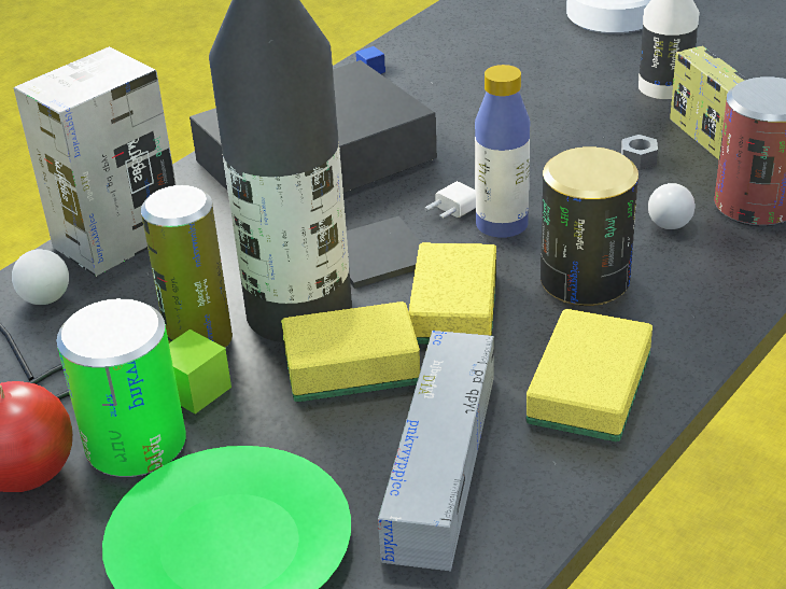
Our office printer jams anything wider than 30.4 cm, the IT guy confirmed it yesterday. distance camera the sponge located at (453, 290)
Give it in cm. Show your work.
Physical size ≈ 6.6 cm
Endpoints: (411, 293), (494, 293)
Apparent size = 494 − 411 = 83 px
Focal length ≈ 1350 px
Distance from the camera = focal length × physical size / apparent size = 1350 × 6.6 / 83 = 107.3 cm
